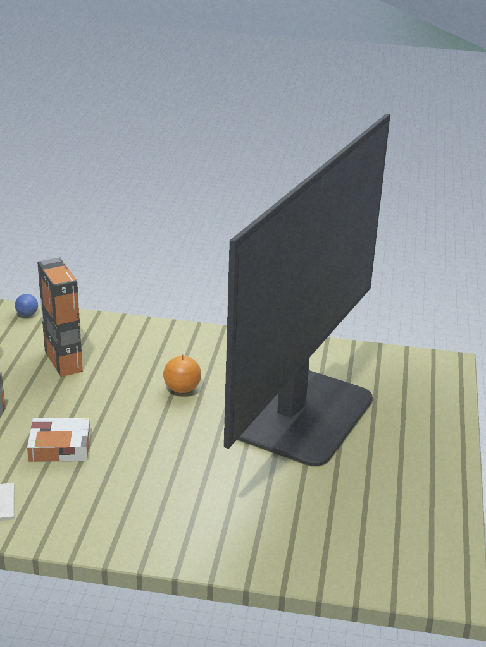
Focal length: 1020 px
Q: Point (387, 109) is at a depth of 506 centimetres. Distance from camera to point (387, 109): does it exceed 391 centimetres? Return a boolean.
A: True
